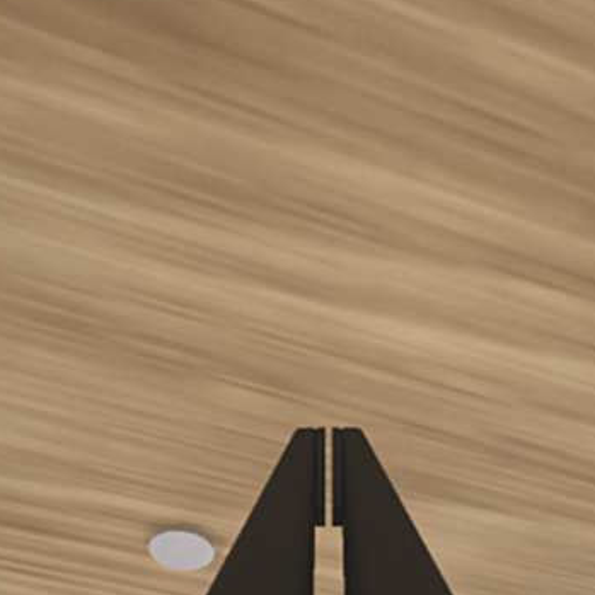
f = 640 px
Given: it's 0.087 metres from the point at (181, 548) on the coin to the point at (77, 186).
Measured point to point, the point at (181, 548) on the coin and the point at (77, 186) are 0.087 metres apart.
